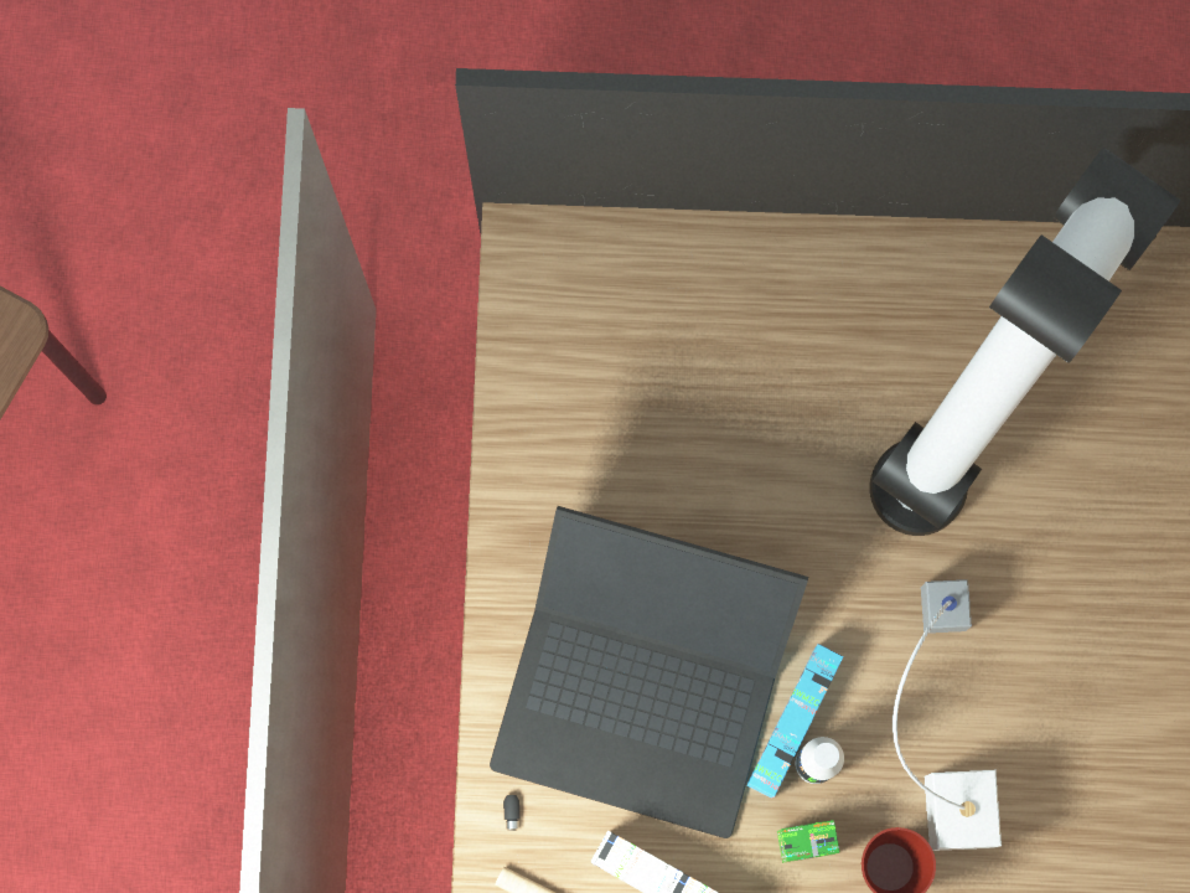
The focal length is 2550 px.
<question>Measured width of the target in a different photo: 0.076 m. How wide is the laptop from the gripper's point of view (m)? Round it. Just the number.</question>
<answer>0.3</answer>
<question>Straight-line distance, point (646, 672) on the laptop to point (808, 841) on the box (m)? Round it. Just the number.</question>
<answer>0.3</answer>
